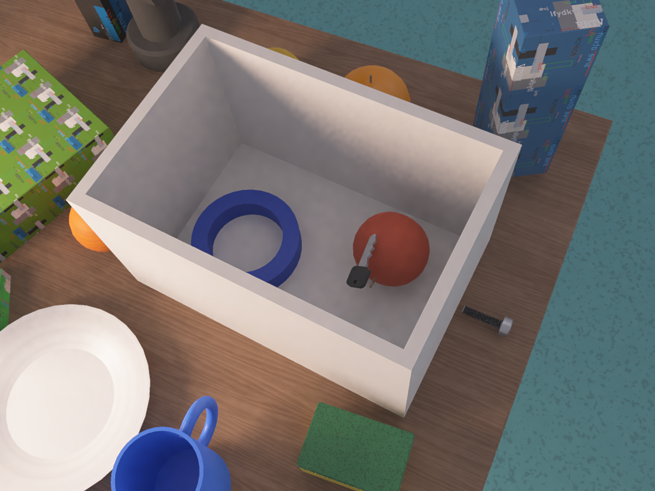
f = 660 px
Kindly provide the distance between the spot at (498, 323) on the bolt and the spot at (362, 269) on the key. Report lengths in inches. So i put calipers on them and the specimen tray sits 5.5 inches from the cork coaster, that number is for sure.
5.6
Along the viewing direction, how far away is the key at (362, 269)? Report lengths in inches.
22.8
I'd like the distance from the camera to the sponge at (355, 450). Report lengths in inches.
21.7
